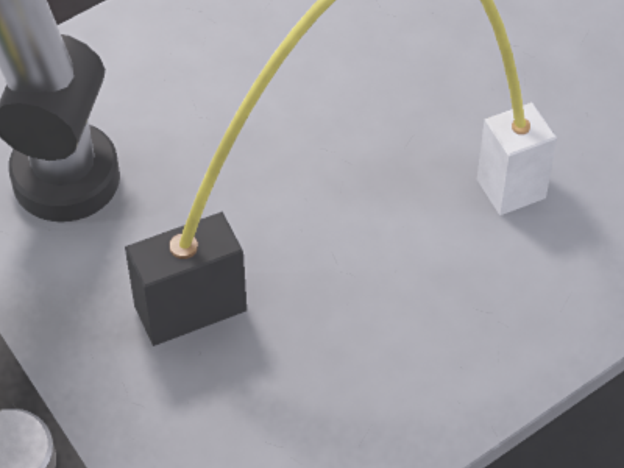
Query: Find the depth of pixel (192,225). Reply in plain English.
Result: The range from the camera to pixel (192,225) is 152cm.
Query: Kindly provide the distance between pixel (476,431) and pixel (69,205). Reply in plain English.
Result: Measured point to point, pixel (476,431) and pixel (69,205) are 46cm apart.
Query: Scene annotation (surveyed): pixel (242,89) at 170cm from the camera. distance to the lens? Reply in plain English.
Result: In camera coordinates, pixel (242,89) has a depth of 170cm.
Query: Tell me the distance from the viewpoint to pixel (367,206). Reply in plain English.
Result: The z-distance from the camera to pixel (367,206) is 161cm.
